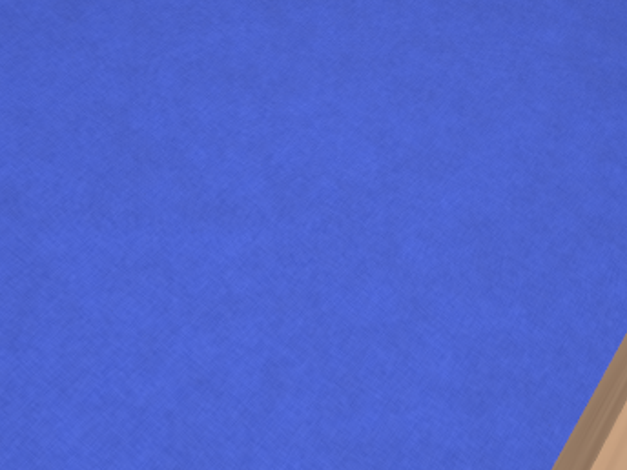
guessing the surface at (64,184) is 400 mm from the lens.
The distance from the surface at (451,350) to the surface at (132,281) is 472 mm.
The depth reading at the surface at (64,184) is 1061 mm.
